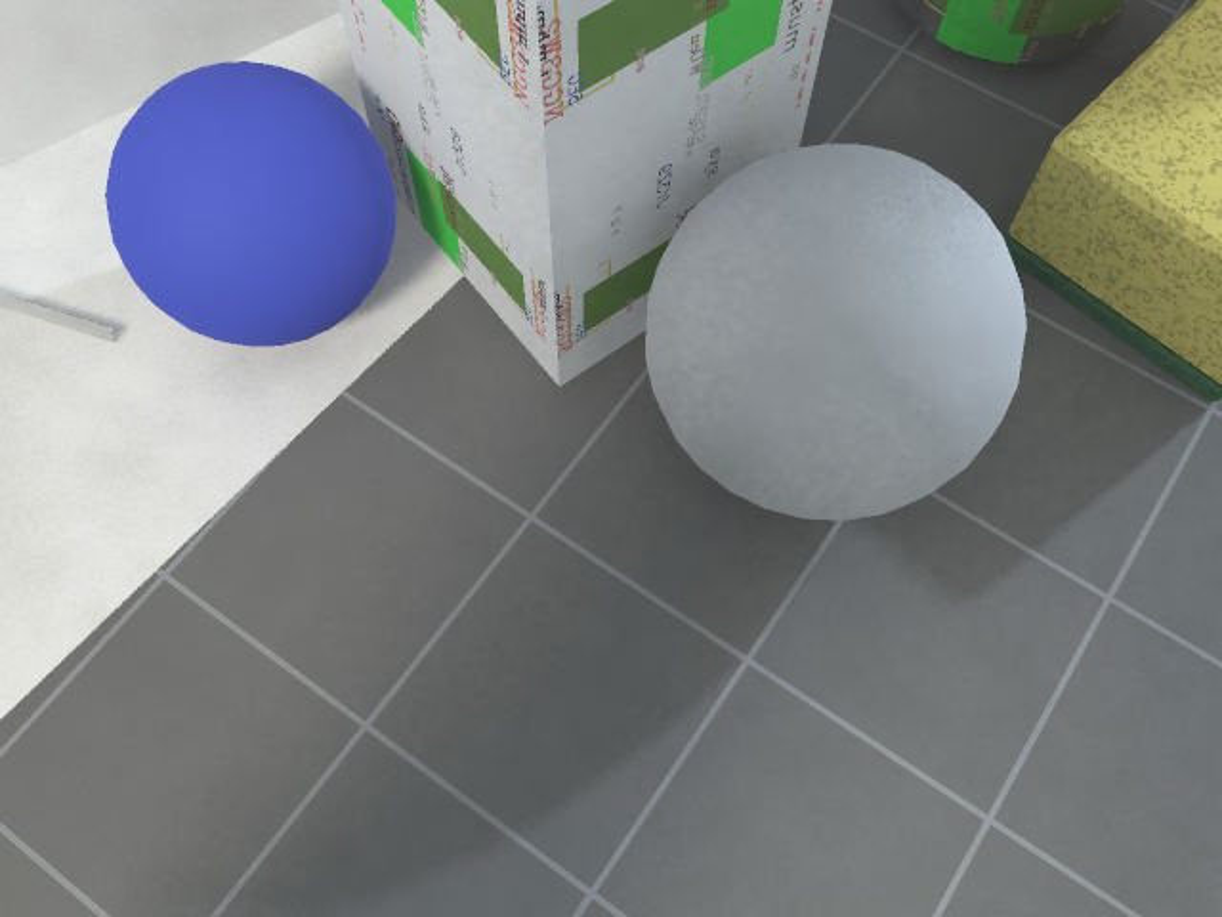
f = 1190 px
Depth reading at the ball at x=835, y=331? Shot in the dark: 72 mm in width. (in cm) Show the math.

Physical size ≈ 6.5 cm
Edges: (648, 318), (1021, 345)
Apparent size = √((1021 − 648)² + (345 − 318)²) = 374 px
Distance from the camera = focal length × physical size ÷ apparent size = 1190 × 6.5 ÷ 374 = 20.7 cm
